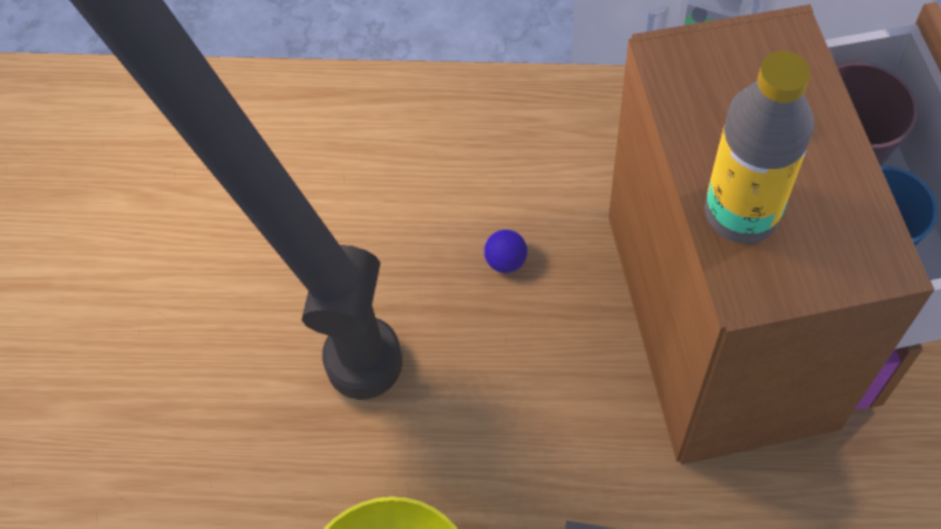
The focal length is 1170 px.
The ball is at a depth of 112 centimetres.
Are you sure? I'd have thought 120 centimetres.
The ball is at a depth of 112 centimetres.
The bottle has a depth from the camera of 73.6 centimetres.
